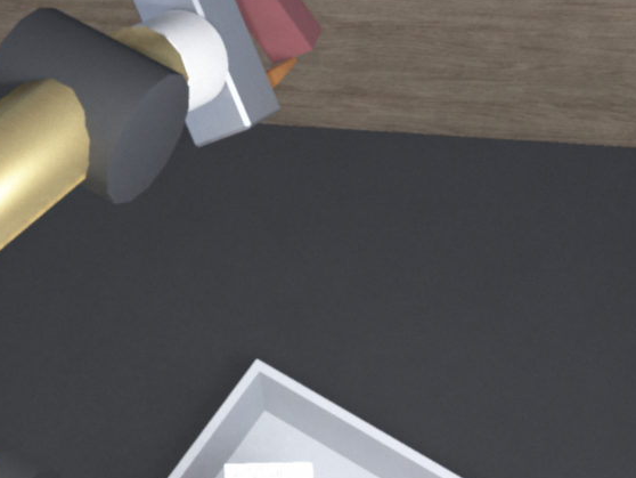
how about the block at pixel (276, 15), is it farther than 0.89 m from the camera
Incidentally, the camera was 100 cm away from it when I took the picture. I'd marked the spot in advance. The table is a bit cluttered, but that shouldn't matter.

yes

